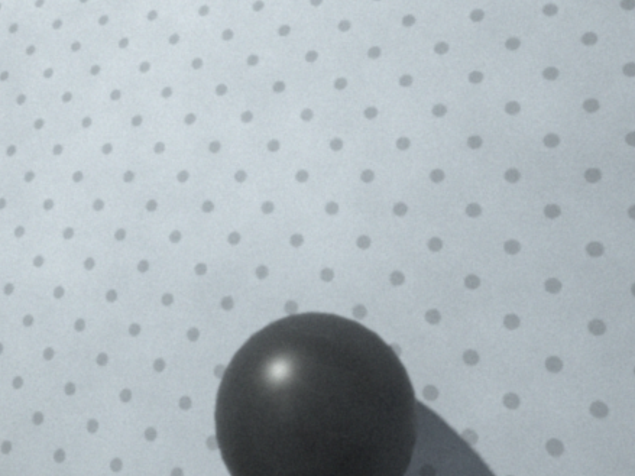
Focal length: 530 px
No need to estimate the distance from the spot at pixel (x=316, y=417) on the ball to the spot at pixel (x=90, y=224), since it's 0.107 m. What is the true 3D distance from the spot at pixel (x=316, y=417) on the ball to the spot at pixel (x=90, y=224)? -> 0.107 m.
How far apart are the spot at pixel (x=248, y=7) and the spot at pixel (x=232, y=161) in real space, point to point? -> 0.052 m.
